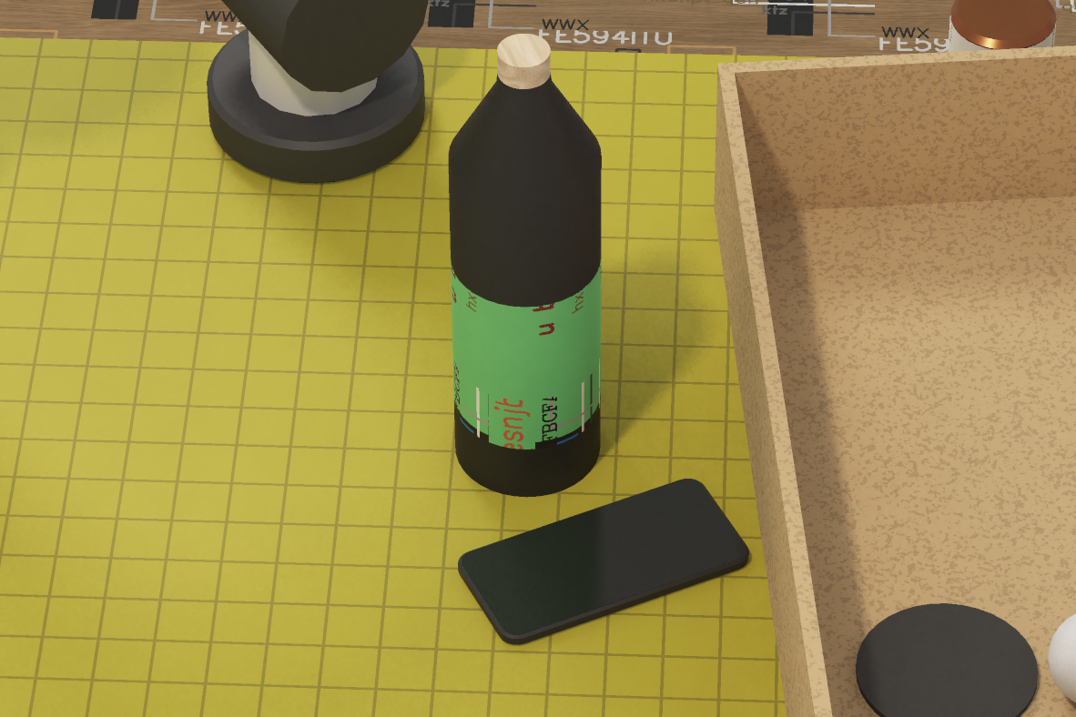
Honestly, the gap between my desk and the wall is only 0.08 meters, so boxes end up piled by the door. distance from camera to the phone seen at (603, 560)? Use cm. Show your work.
Real size ≈ 16.2 cm
Opposite edges: (478, 603), (726, 517)
Apparent size = √((726 − 478)² + (603 − 517)²) = 262 px
Focal length ≈ 4910 px
Distance = focal length × real size ÷ apparent size = 4910 × 16.2 ÷ 262 = 303.6 cm
